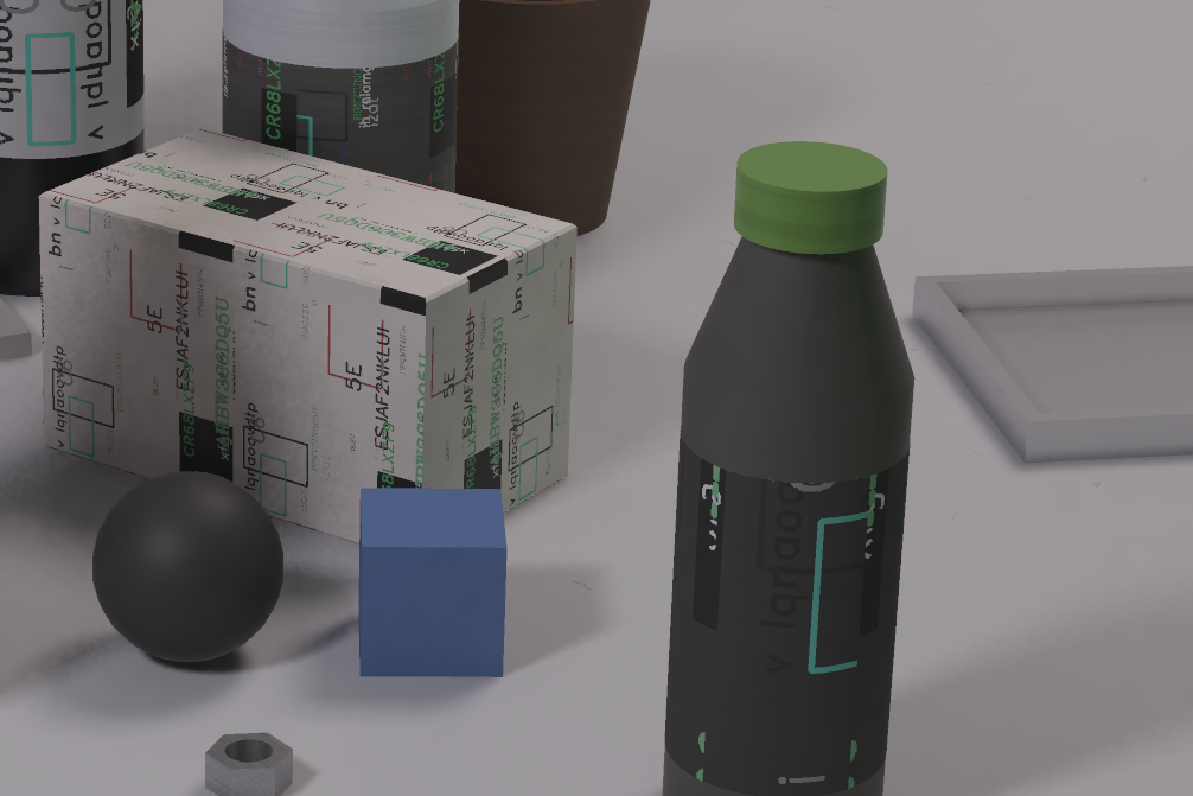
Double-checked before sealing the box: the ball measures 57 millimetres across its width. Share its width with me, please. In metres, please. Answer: 0.057 m.
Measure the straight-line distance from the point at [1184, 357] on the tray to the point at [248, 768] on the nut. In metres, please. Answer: 0.484 m.
